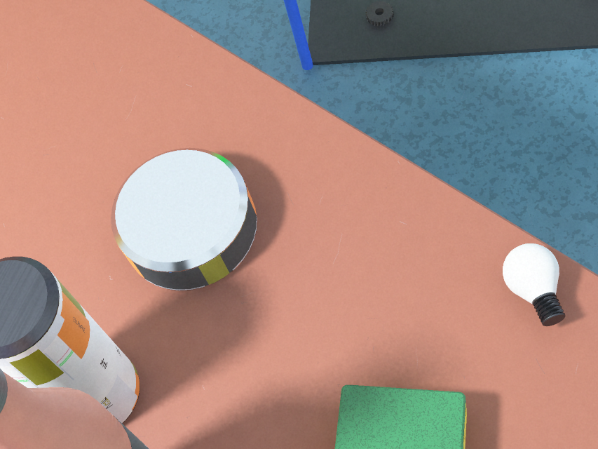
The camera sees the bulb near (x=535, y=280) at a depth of 21.8 in.
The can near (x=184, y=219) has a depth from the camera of 23.7 in.
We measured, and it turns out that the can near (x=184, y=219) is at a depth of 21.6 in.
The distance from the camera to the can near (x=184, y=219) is 21.6 in.
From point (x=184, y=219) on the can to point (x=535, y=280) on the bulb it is 7.4 in.
